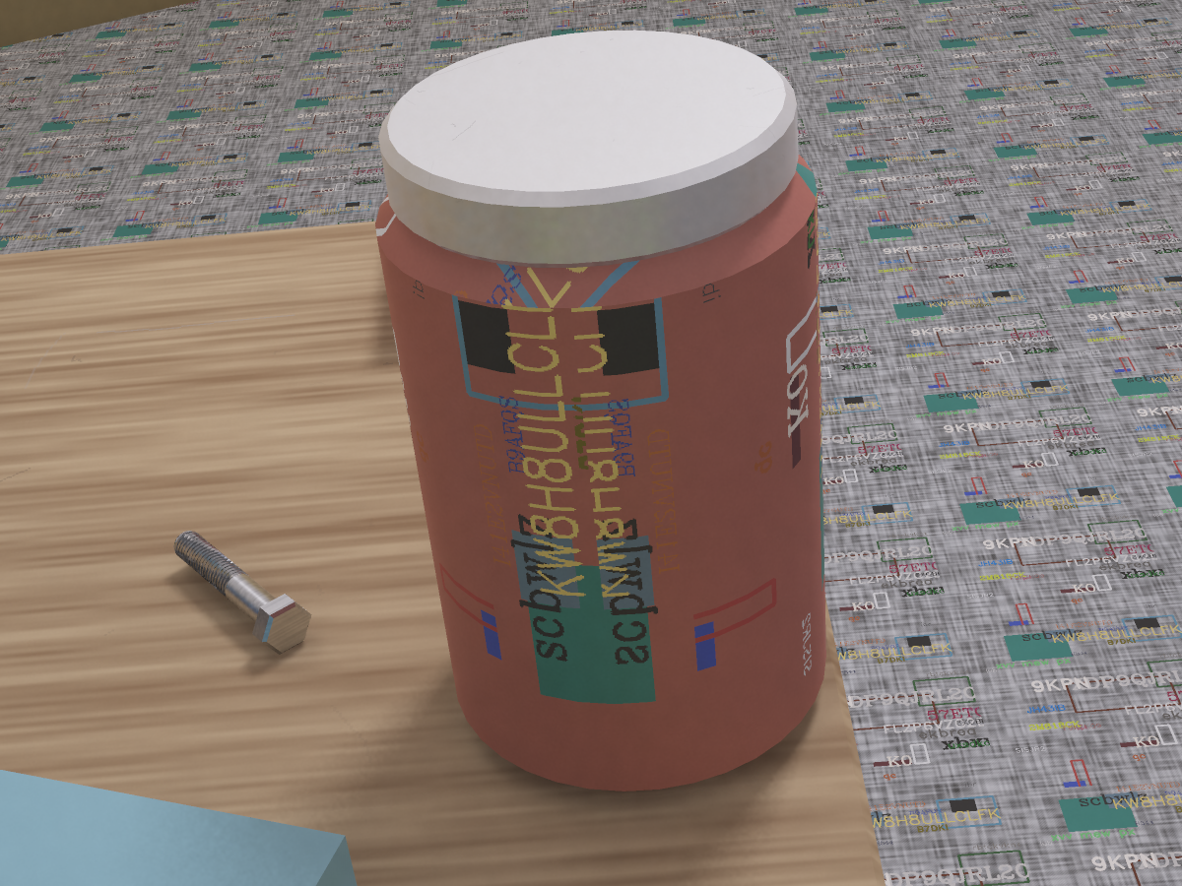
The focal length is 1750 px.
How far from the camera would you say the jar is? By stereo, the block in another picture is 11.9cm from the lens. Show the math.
Physical span ≈ 8.2 cm
Edges: (414, 446), (819, 375)
Span in pixels = sqrt((819 - 414)^2 + (446 - 375)^2) = 411 px
Depth = focal length * physical span / span in pixels = 1750 * 8.2 / 411 = 34.9 cm
